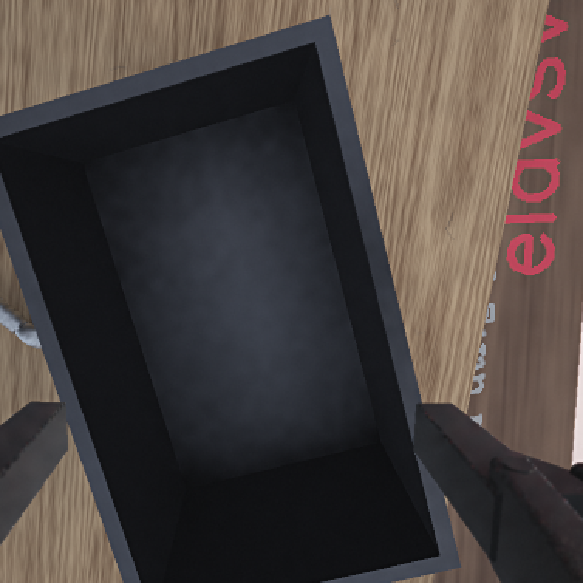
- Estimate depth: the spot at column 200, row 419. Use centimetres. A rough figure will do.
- 22 centimeters.
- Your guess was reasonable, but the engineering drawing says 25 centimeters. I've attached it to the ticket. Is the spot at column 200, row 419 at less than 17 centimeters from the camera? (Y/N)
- N.
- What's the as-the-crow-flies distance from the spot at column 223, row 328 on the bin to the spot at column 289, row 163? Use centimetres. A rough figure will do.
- 9 centimeters.
